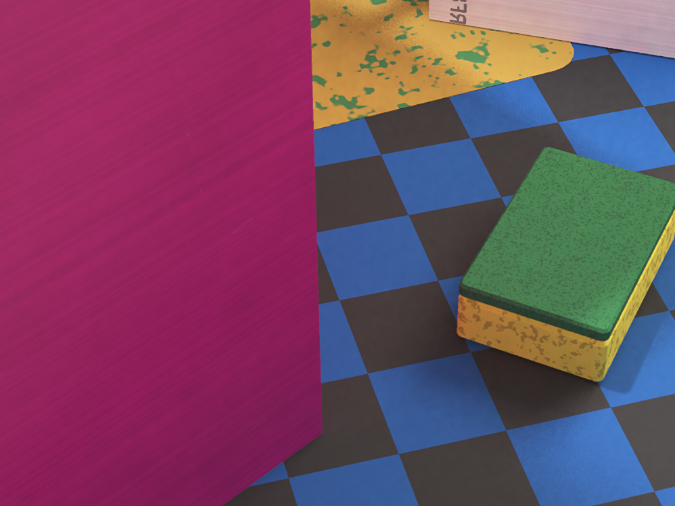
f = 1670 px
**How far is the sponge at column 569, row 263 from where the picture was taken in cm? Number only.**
60.4

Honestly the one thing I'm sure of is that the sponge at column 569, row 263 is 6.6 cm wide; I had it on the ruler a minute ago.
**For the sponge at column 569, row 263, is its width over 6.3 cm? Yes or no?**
Yes.

